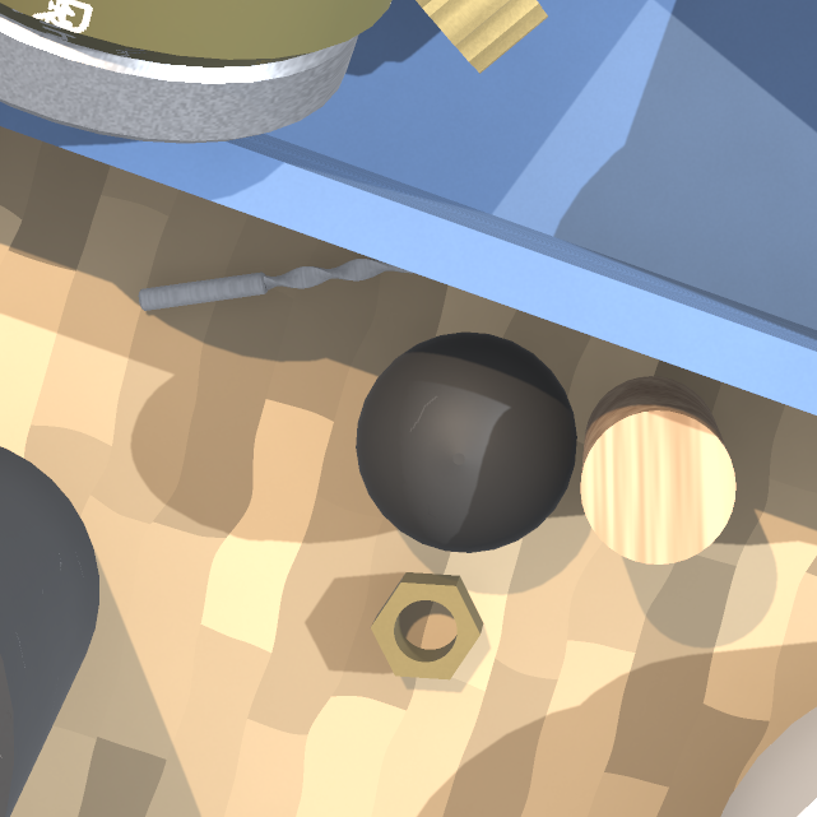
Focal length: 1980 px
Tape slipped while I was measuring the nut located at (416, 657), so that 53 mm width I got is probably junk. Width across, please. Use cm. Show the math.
Distance: about 39.8 cm
Edges: (387, 599), (467, 652)
Apparent span = sqrt((467 - 387)^2 + (652 - 599)^2) = 96 px
Actual span = distance * apparent span / focal length = 39.8 * 96 / 1980 = 1.9 cm
